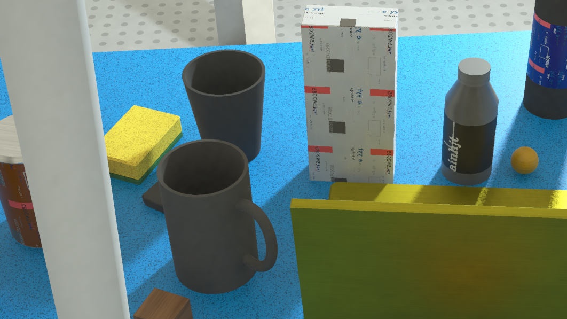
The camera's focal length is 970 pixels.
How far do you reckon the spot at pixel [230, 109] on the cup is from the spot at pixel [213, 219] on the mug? 6.6 inches
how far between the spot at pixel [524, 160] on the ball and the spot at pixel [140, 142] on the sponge 15.1 inches
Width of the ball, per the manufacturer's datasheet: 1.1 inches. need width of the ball 1.1 inches
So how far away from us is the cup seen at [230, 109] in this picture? 38.6 inches
